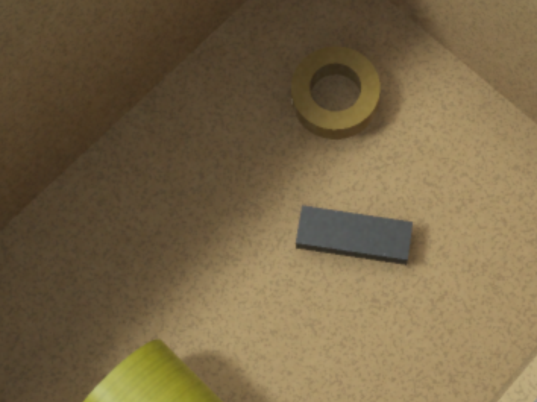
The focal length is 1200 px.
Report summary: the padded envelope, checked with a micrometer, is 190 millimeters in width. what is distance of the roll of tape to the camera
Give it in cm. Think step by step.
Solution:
Actual span: about 5.3 cm
Endpoints: (292, 93), (378, 93)
Apparent span = 378 - 292 = 86 px
Depth = focal length * actual span / apparent span = 1200 * 5.3 / 86 = 74.0 cm
